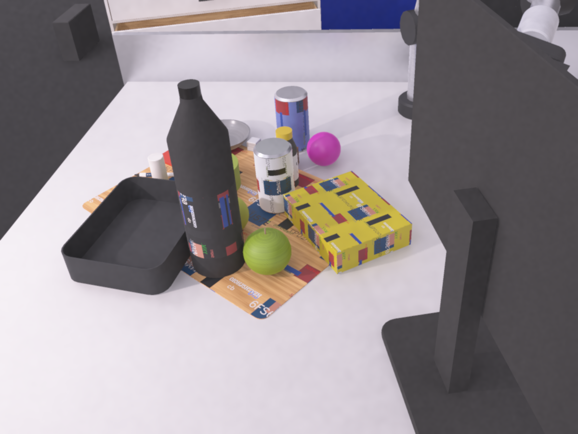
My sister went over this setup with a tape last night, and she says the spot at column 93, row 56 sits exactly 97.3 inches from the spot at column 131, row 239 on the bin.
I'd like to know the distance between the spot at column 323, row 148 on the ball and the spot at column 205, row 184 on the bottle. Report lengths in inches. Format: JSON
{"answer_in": 12.2}
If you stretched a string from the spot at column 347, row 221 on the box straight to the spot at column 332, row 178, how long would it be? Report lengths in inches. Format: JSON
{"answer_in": 4.3}
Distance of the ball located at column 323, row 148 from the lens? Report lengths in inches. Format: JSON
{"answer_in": 39.5}
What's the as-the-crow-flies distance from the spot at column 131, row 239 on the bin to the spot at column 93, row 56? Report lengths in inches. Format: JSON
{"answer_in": 97.3}
